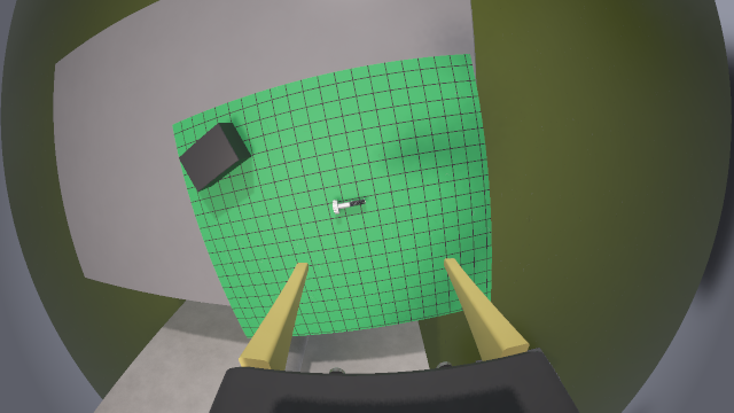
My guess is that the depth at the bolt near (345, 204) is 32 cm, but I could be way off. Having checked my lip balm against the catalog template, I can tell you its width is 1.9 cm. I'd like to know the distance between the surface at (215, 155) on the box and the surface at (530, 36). The Euclidean distance from the surface at (215, 155) on the box to the surface at (530, 36) measures 147.1 cm.
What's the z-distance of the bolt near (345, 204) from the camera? The depth of the bolt near (345, 204) is 35.5 cm.
